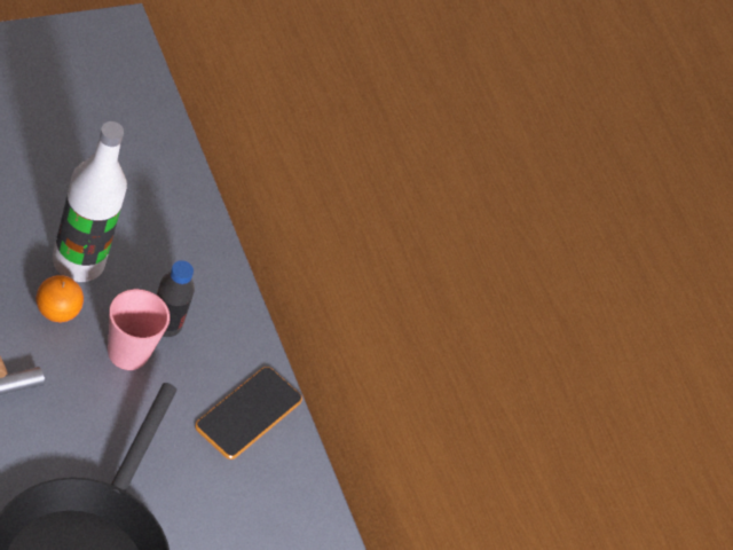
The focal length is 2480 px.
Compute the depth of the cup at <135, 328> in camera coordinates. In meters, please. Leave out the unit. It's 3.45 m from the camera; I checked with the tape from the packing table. 3.45
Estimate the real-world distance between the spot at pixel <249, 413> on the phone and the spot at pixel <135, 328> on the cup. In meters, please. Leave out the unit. 0.2
